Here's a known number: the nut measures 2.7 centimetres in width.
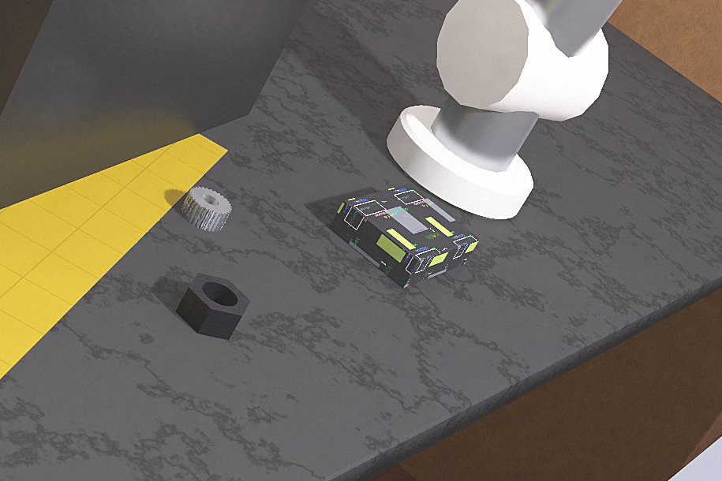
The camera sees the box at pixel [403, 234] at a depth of 82.5 centimetres.
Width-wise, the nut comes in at 2.7 centimetres.
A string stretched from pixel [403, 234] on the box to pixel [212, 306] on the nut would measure 17.6 centimetres.
